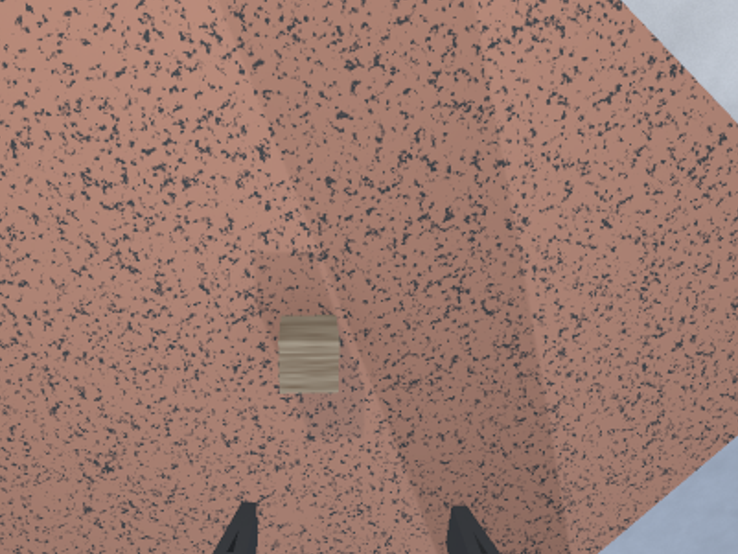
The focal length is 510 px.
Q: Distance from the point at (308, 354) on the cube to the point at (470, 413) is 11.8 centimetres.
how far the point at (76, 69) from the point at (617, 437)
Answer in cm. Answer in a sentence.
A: I get 36.1 centimetres.
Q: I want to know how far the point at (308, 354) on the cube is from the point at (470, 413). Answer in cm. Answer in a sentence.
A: It comes to 11.8 centimetres.
